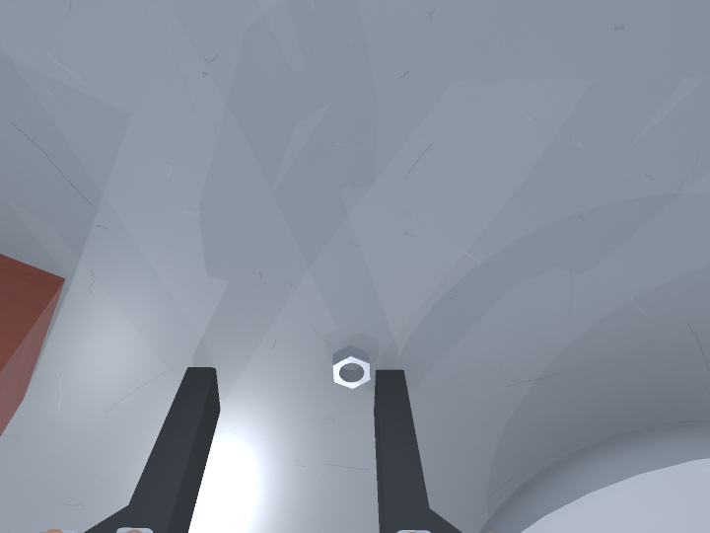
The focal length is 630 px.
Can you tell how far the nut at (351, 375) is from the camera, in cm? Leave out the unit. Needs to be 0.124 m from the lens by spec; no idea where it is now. 17
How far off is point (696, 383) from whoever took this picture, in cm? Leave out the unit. 17.9
